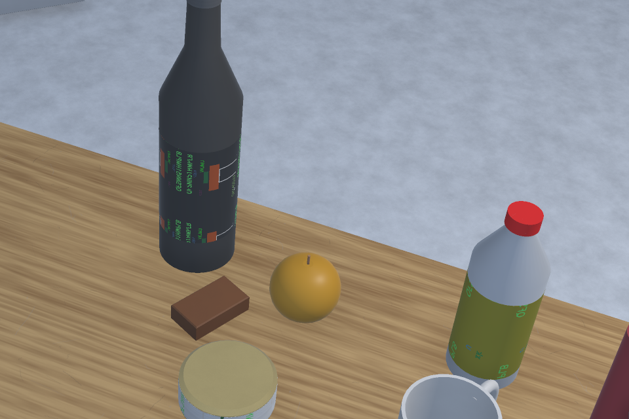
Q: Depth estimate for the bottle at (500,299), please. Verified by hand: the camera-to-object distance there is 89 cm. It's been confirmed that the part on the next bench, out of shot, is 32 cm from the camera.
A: 89 cm
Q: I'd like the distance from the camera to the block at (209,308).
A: 98 cm
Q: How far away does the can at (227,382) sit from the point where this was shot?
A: 90 cm
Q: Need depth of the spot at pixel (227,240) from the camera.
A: 104 cm
